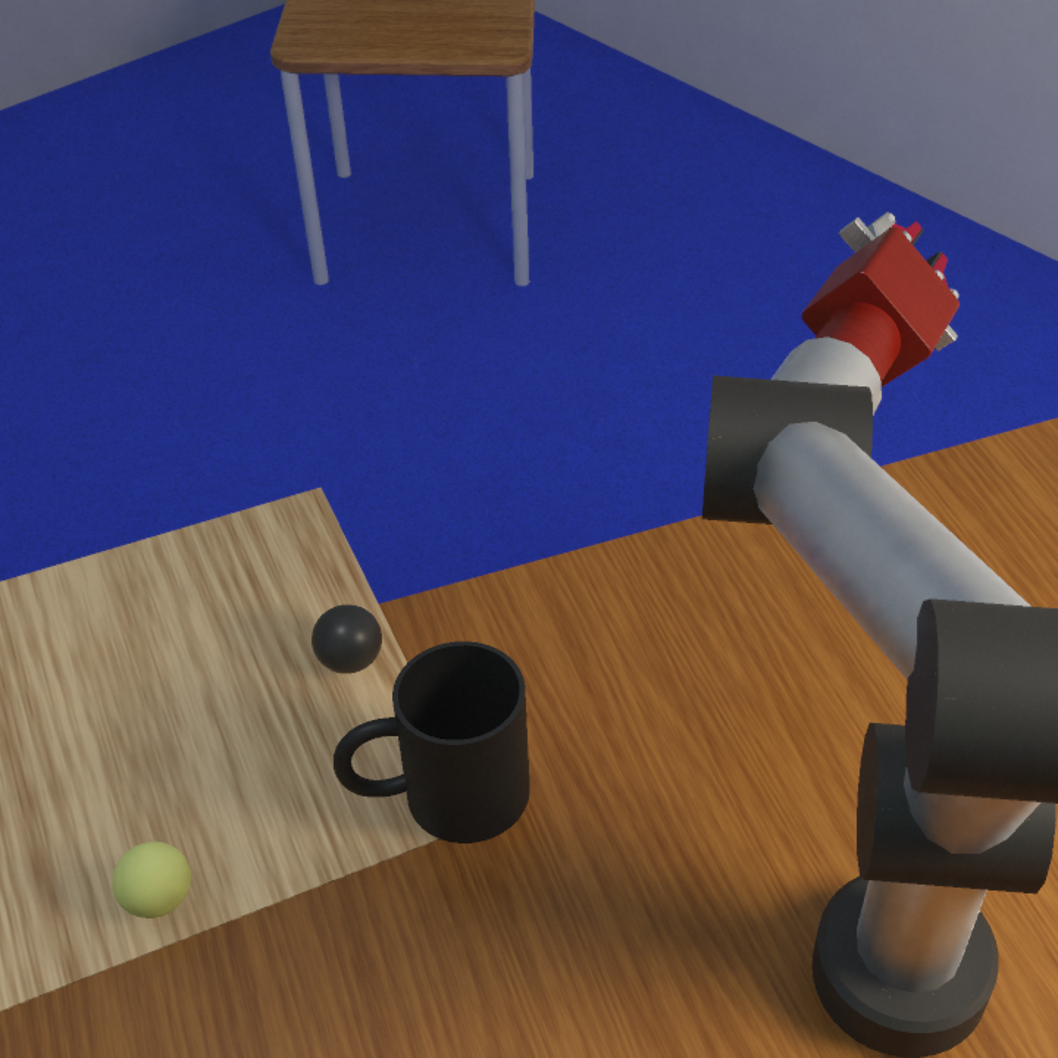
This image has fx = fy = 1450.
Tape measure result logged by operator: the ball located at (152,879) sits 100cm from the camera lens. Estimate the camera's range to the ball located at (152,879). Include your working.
Depth = 100.0 cm (your figure)
Answer: 100.0 cm
